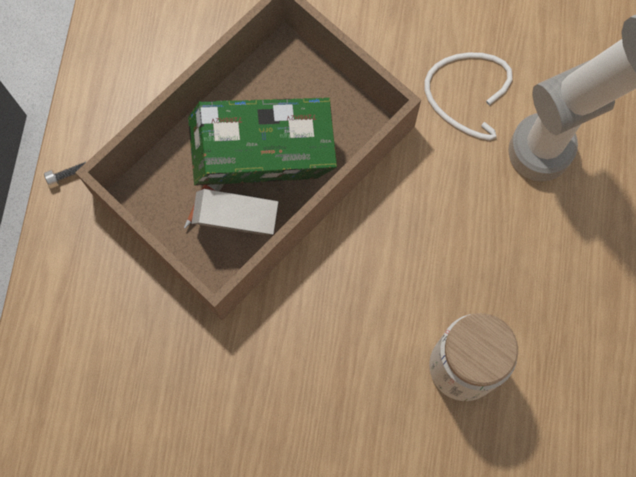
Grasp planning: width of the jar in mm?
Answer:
68 mm
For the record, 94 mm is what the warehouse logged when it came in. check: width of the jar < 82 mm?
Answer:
No
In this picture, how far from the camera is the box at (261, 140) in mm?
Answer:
1351 mm
